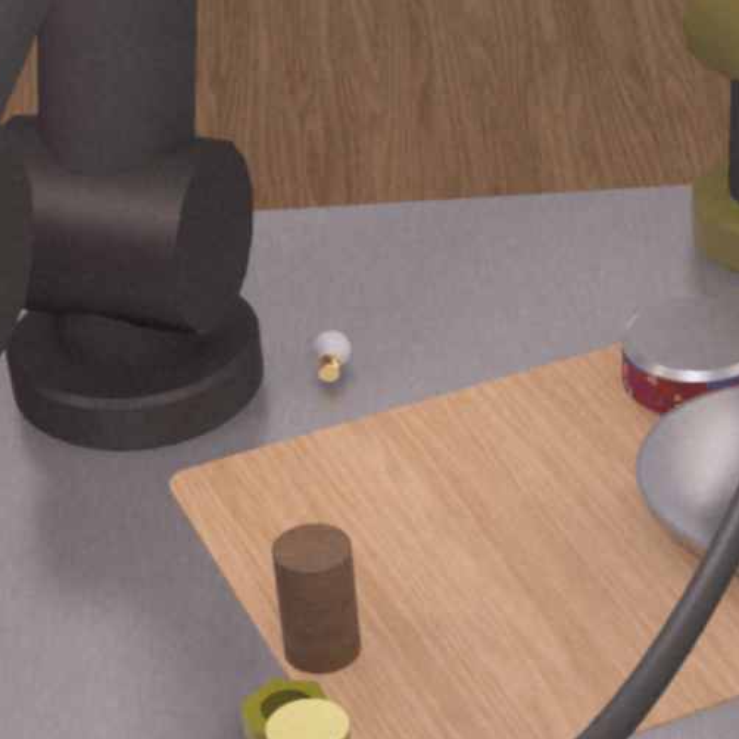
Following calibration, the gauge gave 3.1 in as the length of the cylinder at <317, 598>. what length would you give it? 3.1 in
